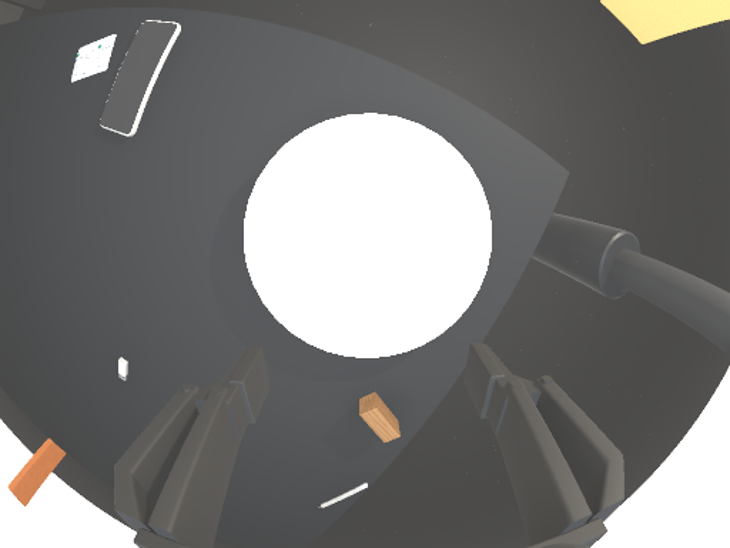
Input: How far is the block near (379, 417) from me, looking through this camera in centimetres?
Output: 31.3cm
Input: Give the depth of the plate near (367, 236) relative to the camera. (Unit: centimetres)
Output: 28cm
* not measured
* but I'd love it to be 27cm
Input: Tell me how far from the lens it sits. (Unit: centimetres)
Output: 28cm
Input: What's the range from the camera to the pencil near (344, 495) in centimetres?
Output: 40cm
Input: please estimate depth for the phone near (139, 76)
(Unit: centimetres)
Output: 21.3cm
